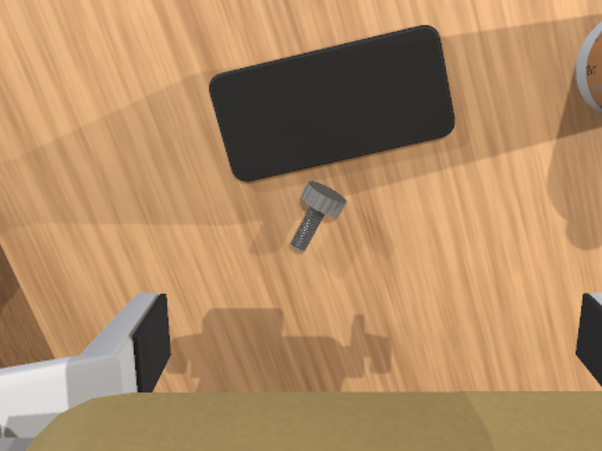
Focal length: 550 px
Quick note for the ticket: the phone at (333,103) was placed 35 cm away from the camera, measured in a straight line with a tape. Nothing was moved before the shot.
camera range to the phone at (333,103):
35 cm.
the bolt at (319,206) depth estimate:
35.1 cm.
